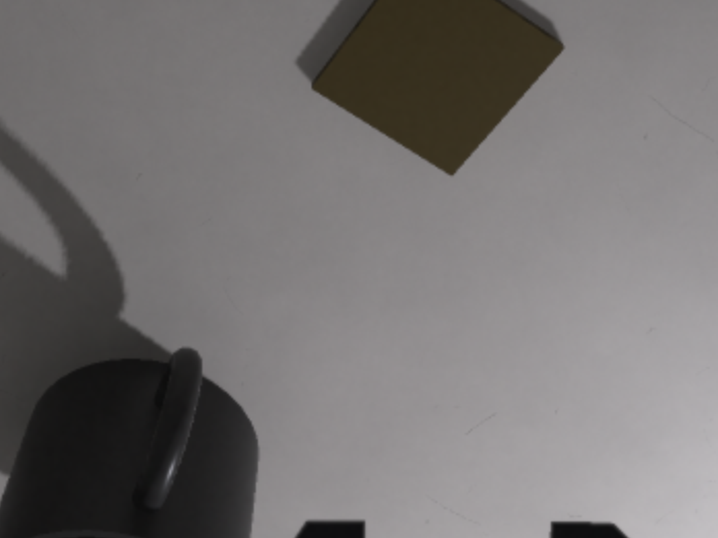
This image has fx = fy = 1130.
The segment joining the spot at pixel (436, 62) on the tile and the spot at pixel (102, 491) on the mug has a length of 16.6 centimetres.
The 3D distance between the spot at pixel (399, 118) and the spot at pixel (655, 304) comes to 11.4 centimetres.
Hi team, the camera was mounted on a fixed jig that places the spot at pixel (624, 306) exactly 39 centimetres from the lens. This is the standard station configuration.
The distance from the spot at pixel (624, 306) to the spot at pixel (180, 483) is 16 centimetres.
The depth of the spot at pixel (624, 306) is 39 centimetres.
